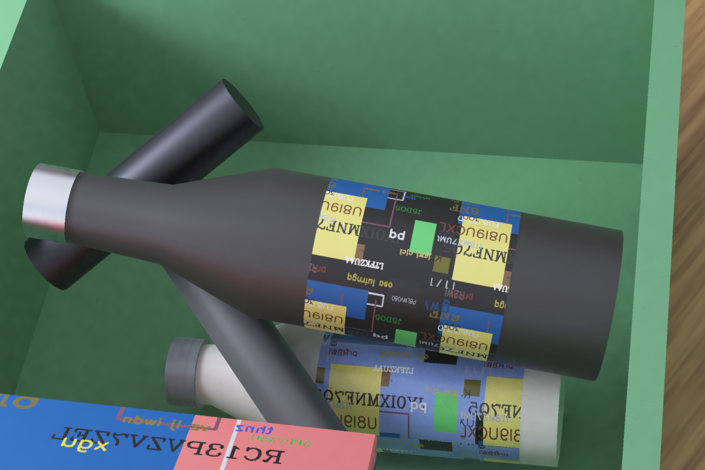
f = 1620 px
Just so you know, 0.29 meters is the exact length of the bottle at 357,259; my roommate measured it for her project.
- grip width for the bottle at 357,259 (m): 0.074
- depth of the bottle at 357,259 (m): 0.763
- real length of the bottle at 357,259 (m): 0.29
